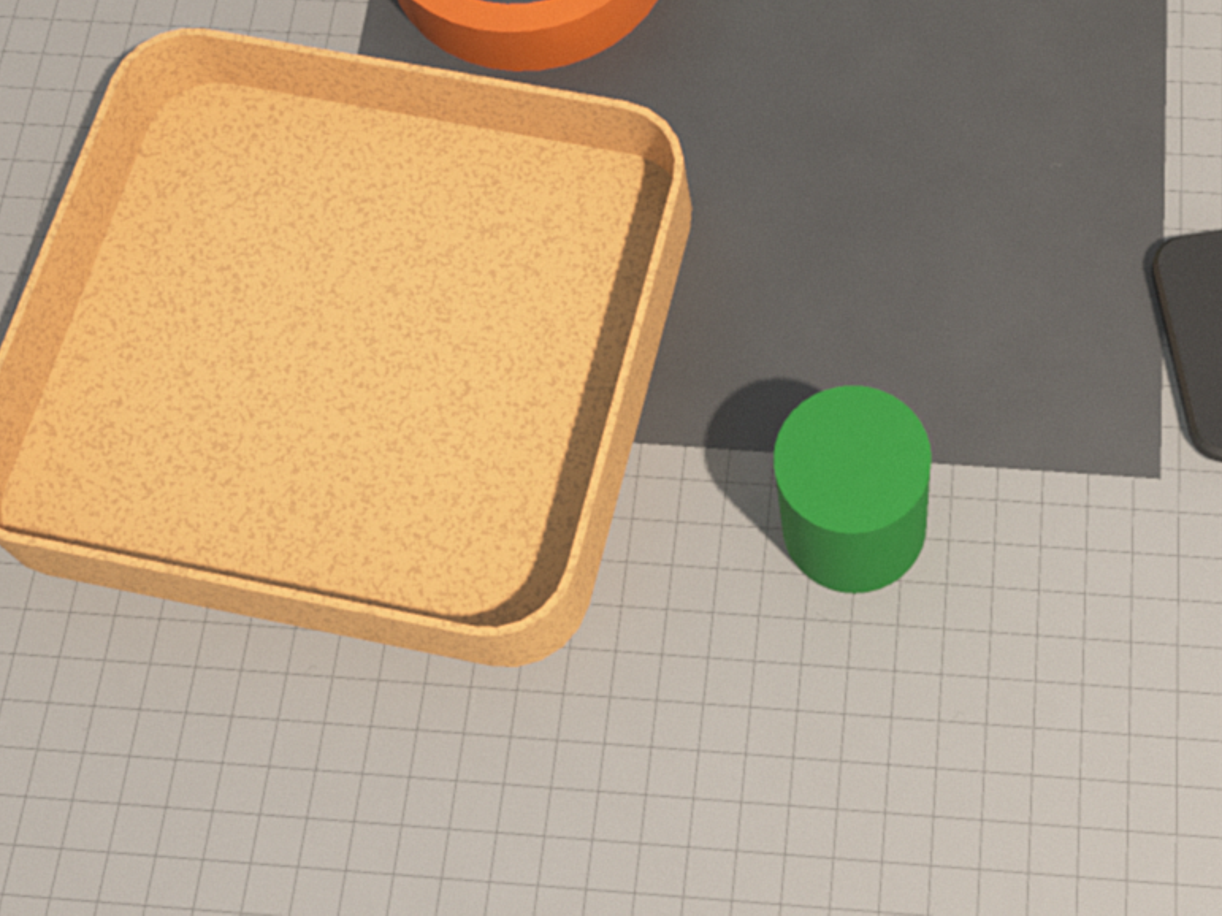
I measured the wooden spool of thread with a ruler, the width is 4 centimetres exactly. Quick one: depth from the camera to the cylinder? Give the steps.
Real size ≈ 4.1 cm
Opposite edges: (778, 499), (929, 480)
Size in pixels = sqrt((929 - 778)^2 + (499 - 480)^2) = 152 px
Focal length ≈ 2090 px
Depth = focal length * real size / size in pixels = 2090 * 4.1 / 152 = 56.4 cm
